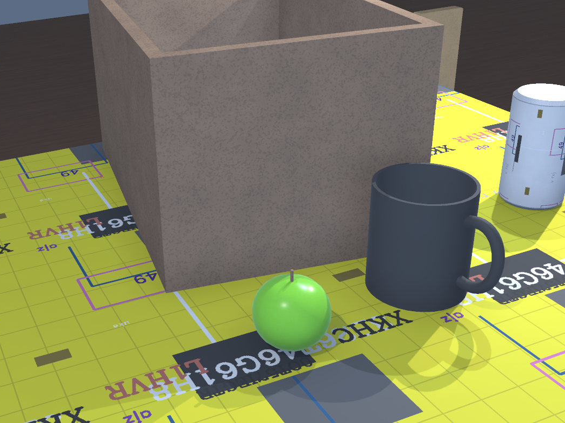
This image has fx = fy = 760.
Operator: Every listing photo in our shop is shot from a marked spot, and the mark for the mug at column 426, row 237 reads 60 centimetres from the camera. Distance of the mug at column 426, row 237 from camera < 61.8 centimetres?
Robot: Yep
